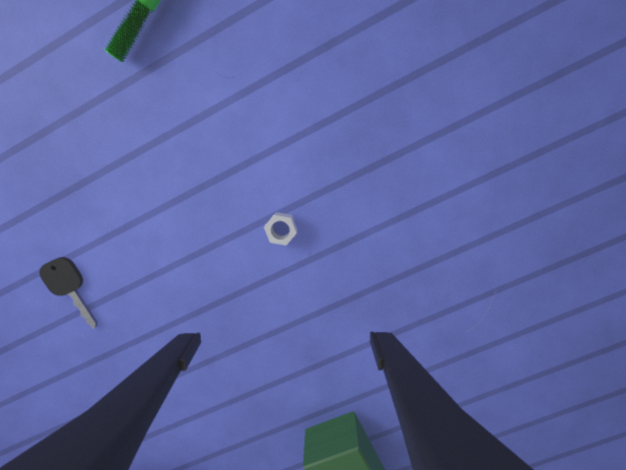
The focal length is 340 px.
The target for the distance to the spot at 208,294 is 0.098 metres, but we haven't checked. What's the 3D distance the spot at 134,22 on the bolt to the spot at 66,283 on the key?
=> approximately 0.184 metres
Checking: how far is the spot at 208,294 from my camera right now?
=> approximately 0.252 metres
